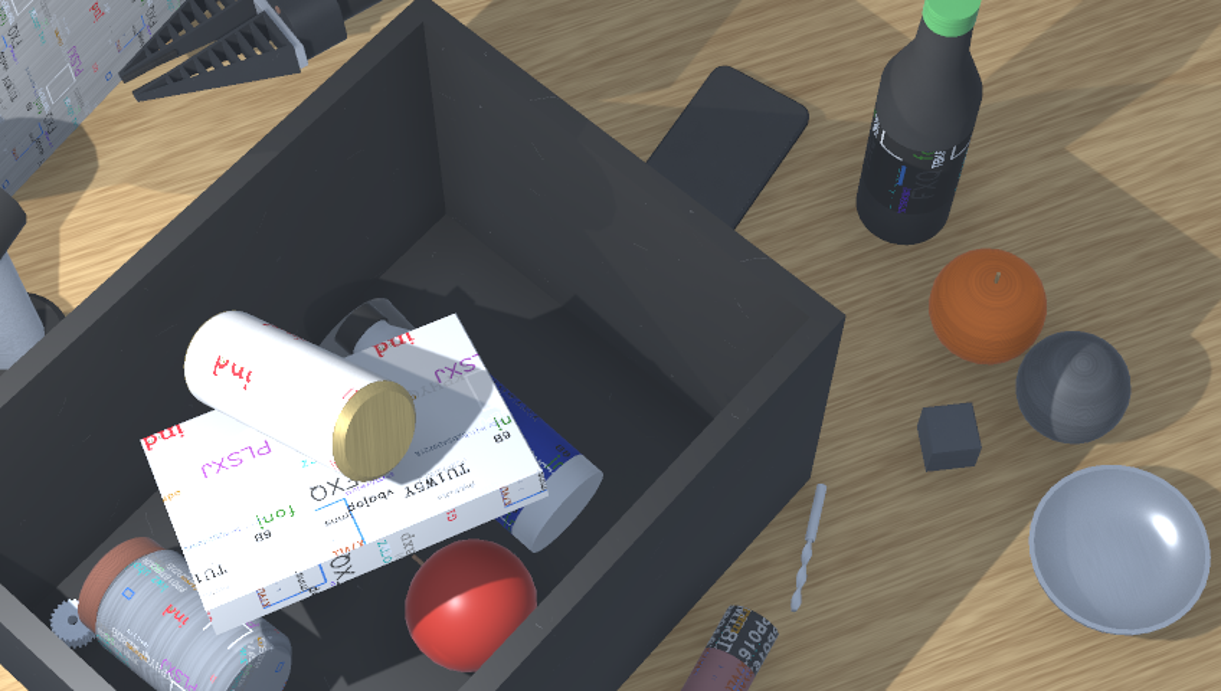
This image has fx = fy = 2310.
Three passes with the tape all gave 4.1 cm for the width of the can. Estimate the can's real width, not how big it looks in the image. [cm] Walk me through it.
Physical span ≈ 4.1 cm (as stated)
So the width is 4.1 cm.
